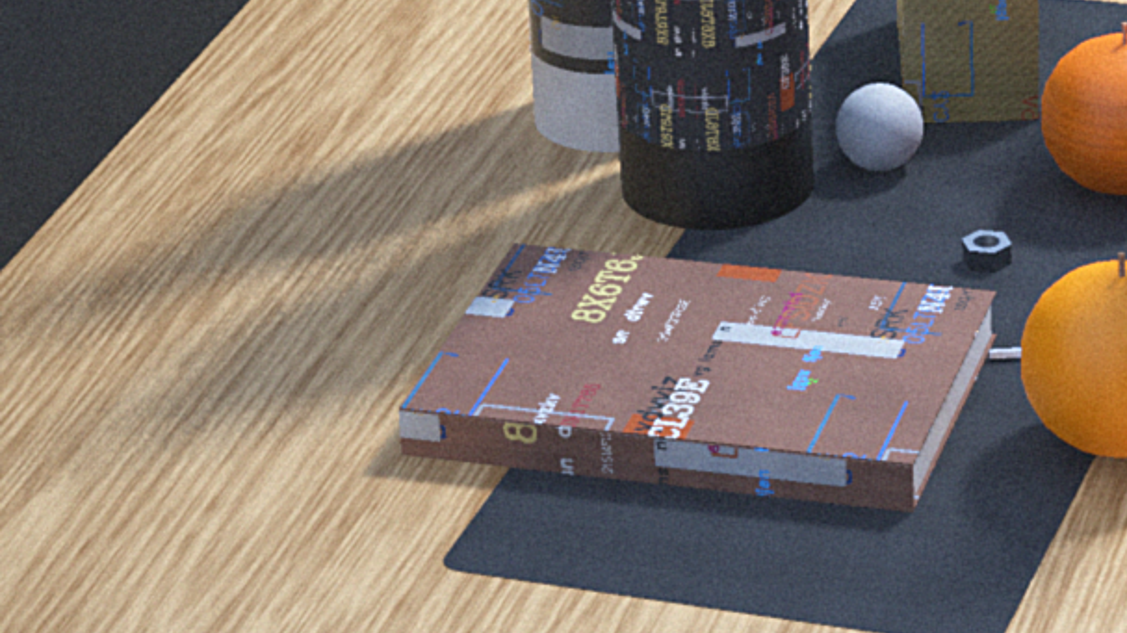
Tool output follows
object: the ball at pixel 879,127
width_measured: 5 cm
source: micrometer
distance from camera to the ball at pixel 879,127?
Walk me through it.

Real size ≈ 5.0 cm (from the question)
Endpoints: (849, 157), (910, 96)
Size in the image = √((910 − 849)² + (157 − 96)²) = 86 px
Focal length ≈ 4490 px
Depth = focal length × real size / size in the image = 4490 × 5.0 / 86 = 261.0 cm
